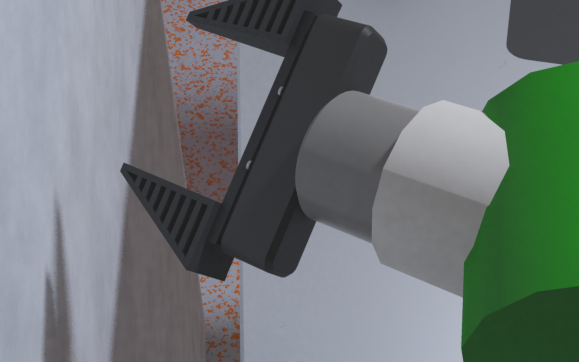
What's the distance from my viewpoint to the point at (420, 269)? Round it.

The range from the camera to the point at (420, 269) is 33 centimetres.

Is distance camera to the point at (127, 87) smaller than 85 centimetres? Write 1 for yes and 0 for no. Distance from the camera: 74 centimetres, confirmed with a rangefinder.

1

